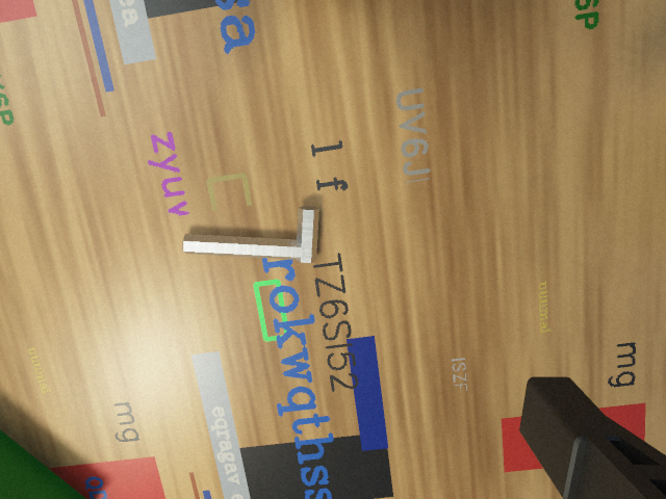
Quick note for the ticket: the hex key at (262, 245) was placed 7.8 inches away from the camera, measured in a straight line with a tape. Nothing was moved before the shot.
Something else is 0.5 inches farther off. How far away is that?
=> 8.3 inches
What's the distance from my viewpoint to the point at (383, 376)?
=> 8.8 inches
